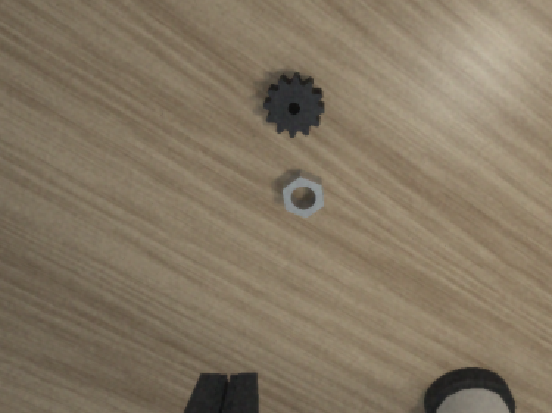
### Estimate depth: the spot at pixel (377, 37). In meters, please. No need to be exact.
~0.38 m

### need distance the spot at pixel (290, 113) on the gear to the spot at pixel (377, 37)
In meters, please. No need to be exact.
~0.09 m

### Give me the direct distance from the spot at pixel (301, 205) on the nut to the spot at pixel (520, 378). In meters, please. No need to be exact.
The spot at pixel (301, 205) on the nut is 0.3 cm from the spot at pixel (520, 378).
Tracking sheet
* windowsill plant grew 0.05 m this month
About 0.3 m, going by the photo. Is 0.3 cm a typo?

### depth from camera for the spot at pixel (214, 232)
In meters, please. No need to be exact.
~0.46 m

